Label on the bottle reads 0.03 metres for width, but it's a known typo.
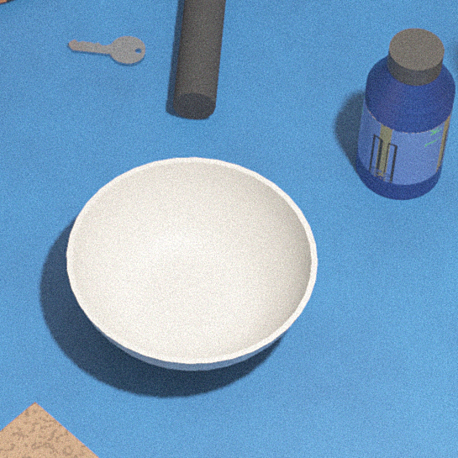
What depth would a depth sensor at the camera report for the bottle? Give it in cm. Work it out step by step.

Physical size ≈ 4.9 cm
Endpoints: (363, 106), (450, 121)
Apparent size = sqrt((450 - 363)^2 + (121 - 106)^2) = 88 px
Focal length ≈ 2300 px
Depth = focal length * physical size / apparent size = 2300 * 4.9 / 88 = 128.1 cm
